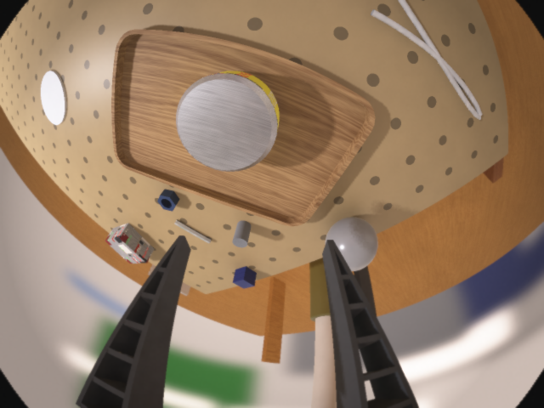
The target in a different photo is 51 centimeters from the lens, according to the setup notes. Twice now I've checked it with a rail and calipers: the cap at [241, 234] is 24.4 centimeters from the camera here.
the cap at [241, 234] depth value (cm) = 24.4
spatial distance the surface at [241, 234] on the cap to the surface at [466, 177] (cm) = 31.8
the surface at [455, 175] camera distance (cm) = 17.7
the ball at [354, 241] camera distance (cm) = 19.4
